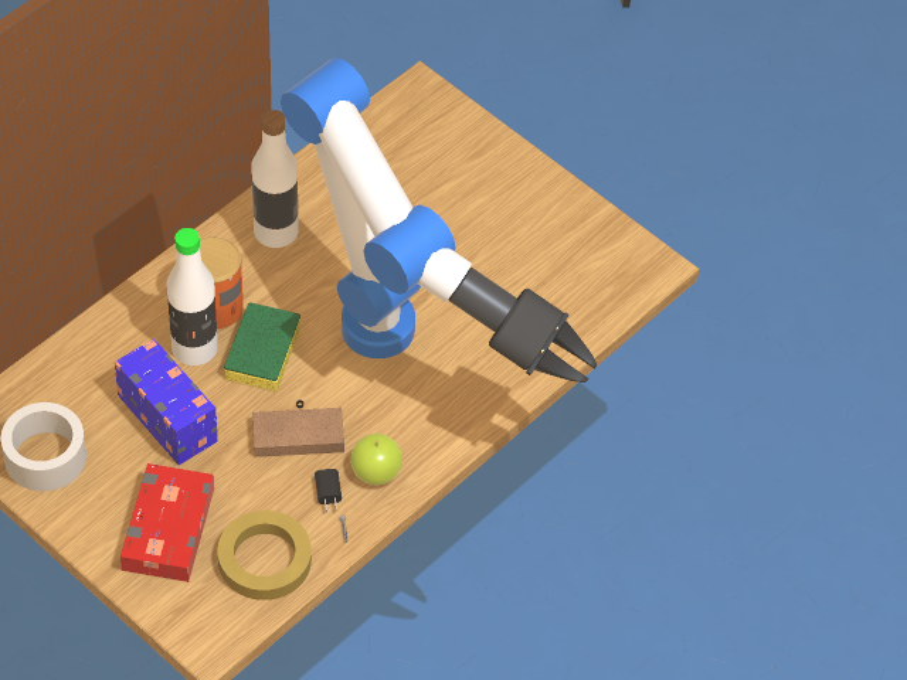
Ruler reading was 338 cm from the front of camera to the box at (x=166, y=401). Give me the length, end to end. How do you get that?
Distance ≈ 338.0 cm (as stated)
Opposite edges: (126, 355), (206, 447)
Size in the image = √((206 − 126)² + (447 − 355)²) = 122 px
Focal length ≈ 2670 px
Physical size = distance × size in the image / focal length = 338.0 × 122 / 2670 = 15.4 cm
